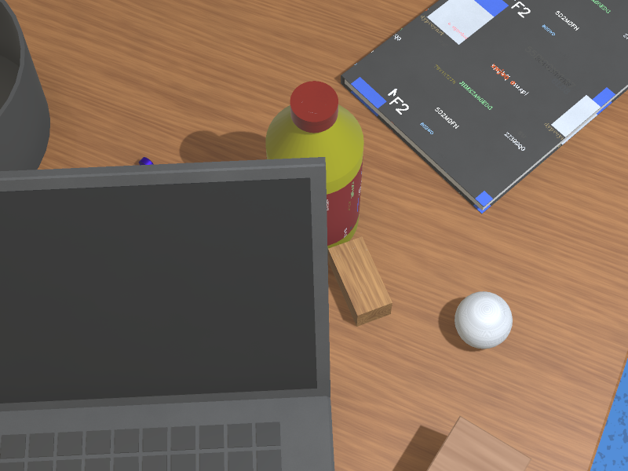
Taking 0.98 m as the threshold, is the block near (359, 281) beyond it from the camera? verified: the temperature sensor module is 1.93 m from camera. Nope.
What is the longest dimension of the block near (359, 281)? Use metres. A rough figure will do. 0.06
